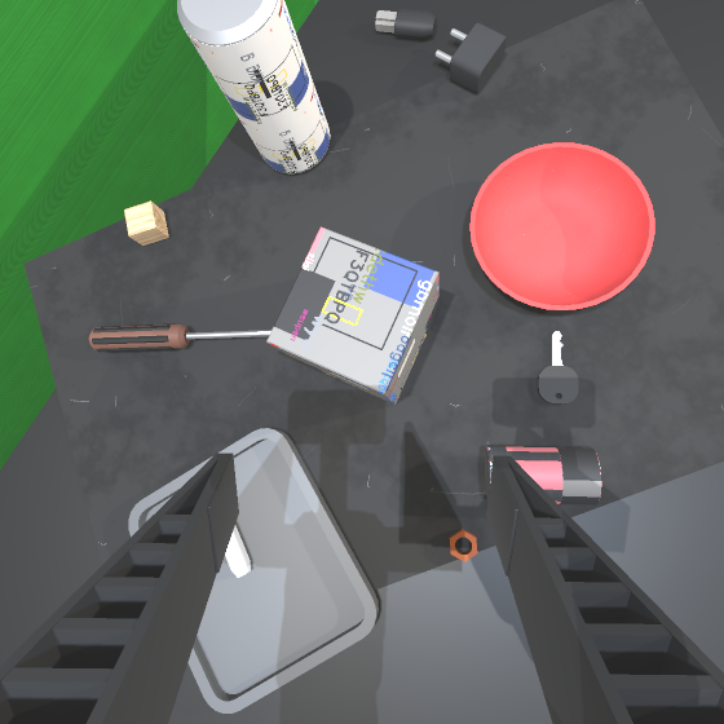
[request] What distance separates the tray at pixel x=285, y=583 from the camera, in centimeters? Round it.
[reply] 34
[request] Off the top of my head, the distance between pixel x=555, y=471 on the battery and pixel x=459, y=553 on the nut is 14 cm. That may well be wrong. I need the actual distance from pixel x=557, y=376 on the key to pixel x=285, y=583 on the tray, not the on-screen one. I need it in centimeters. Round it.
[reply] 22
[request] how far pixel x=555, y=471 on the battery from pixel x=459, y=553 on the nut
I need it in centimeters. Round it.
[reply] 8
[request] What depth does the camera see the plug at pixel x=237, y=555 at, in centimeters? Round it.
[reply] 34
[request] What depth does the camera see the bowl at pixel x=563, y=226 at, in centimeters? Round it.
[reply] 35
